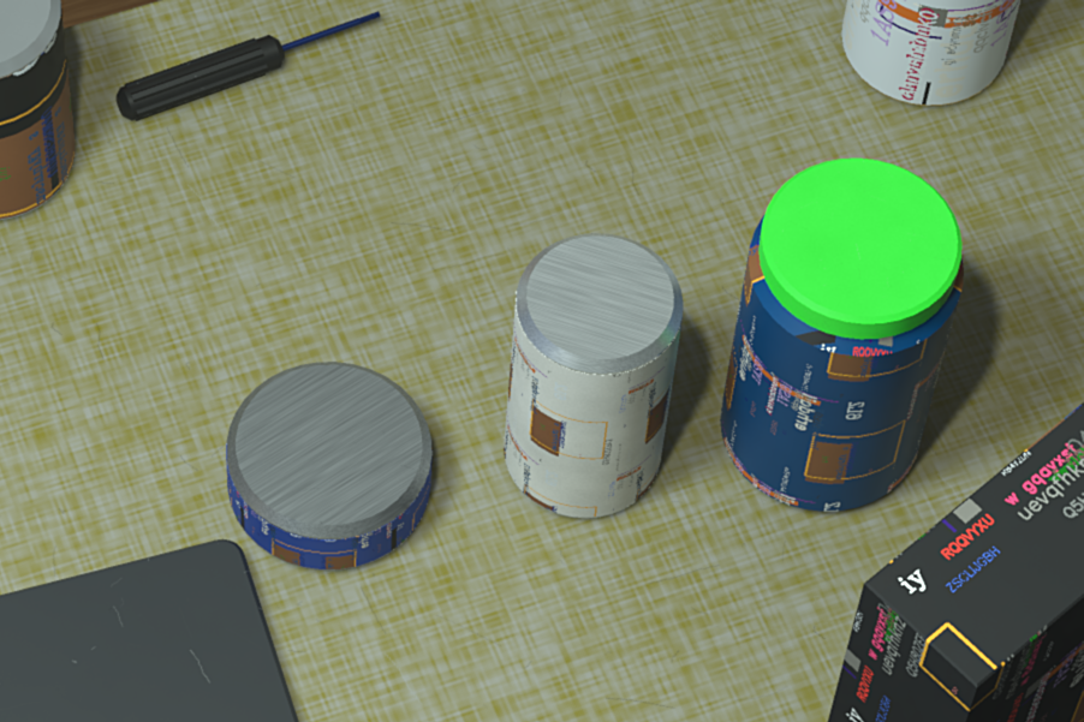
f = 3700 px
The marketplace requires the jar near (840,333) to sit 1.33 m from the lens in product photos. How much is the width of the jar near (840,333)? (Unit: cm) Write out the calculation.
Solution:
Distance from the camera ≈ 146.7 cm
Opposite edges: (739, 309), (943, 360)
Size in pixels = √((943 - 739)² + (360 - 309)²) = 210 px
Actual size = distance from the camera · size in pixels / focal length = 146.7 · 210 / 3700 = 8.3 cm
